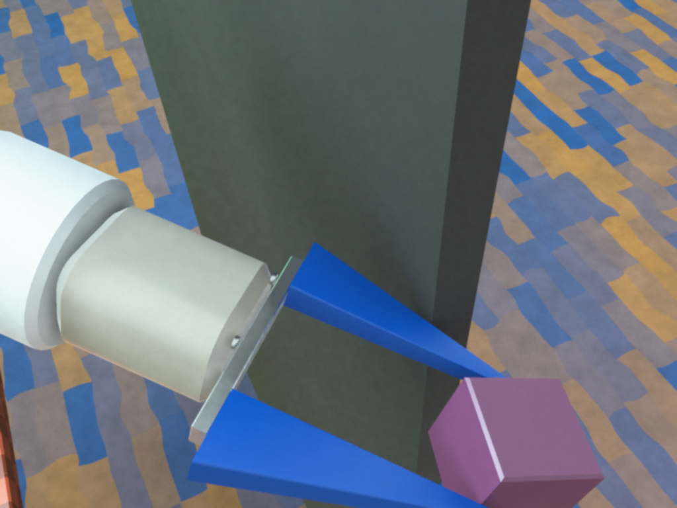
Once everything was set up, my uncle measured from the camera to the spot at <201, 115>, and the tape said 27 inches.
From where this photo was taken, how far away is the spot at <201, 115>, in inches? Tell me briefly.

That's 27 inches.

